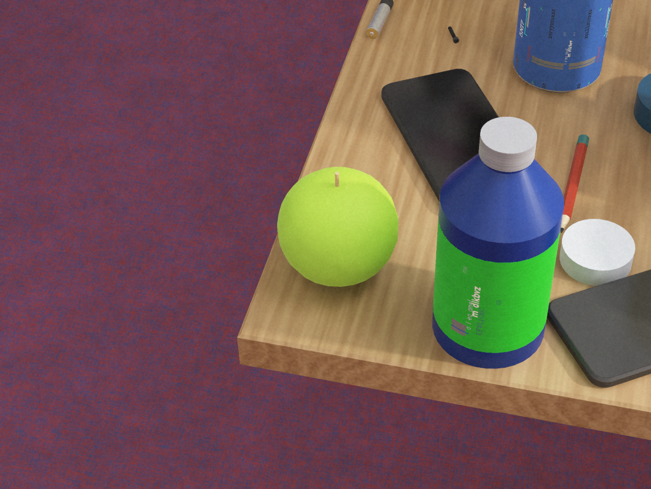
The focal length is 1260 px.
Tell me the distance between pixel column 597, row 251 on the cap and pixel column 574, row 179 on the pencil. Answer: It's about 77 millimeters.
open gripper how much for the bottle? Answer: Somewhere near 67 millimeters.
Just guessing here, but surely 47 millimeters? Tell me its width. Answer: It's about 67 millimeters across.
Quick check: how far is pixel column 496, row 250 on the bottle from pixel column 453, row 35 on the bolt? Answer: About 343 millimeters.
